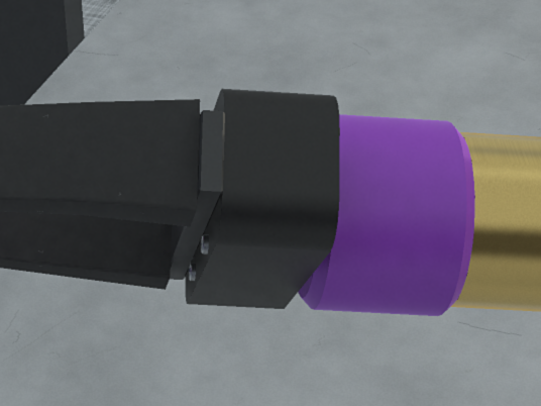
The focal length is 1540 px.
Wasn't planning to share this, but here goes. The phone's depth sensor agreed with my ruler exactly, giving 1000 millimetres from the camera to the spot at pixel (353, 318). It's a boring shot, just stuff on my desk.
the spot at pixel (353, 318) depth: 1000 millimetres
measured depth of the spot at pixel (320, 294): 549 millimetres
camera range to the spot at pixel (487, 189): 546 millimetres
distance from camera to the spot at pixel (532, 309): 575 millimetres
